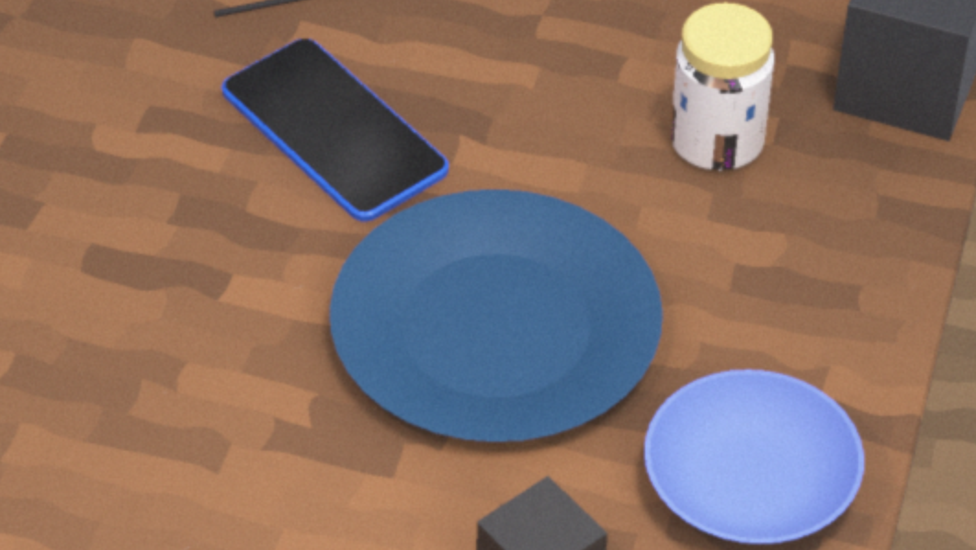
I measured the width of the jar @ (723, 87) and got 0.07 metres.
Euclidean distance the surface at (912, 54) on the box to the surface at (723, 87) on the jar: 0.15 metres
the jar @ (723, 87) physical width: 0.07 metres
